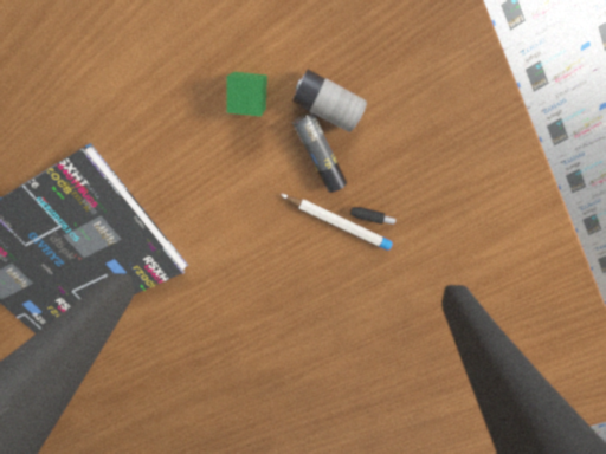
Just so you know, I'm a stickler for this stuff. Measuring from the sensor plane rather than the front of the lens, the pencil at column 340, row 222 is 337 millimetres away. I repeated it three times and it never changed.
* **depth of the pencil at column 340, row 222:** 337 millimetres
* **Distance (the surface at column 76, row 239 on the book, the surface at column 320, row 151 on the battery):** 246 millimetres
